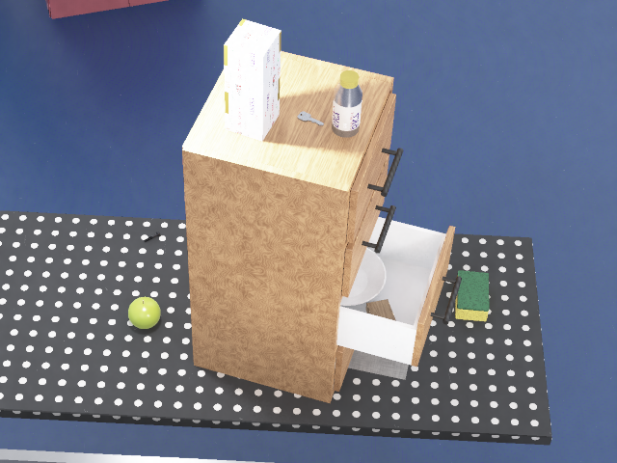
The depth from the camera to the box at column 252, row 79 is 2.03 metres.
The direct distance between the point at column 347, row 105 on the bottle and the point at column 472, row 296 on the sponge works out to 0.71 metres.
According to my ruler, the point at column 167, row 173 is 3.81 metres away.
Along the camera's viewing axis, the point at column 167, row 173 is 3.81 metres out.
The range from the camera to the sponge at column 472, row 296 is 2.61 metres.
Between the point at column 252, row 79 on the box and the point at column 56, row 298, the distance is 0.83 metres.
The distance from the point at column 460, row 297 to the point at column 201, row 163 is 0.74 metres.
